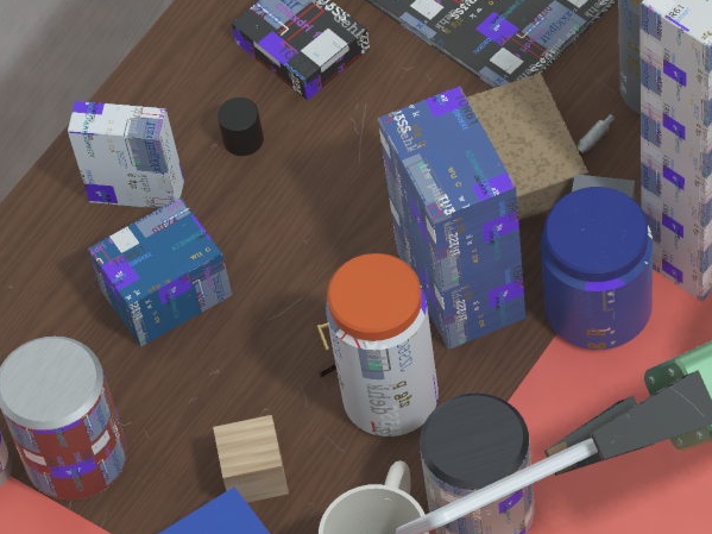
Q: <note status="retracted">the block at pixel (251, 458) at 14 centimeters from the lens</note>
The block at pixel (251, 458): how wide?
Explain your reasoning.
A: Distance from the camera ≈ 197.3 cm
Edges: (221, 466), (280, 454)
Size in pixels = √((280 - 221)² + (466 - 454)²) = 60 px
Focal length ≈ 2820 px
Real size = distance from the camera × size in pixels / focal length = 197.3 × 60 / 2820 = 4.2 cm
